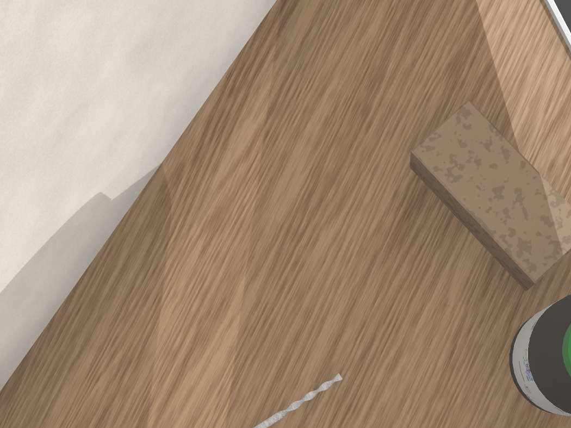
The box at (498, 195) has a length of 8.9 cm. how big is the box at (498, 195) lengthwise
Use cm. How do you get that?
Real size = 8.9 cm (your figure)
Answer: 8.9 cm
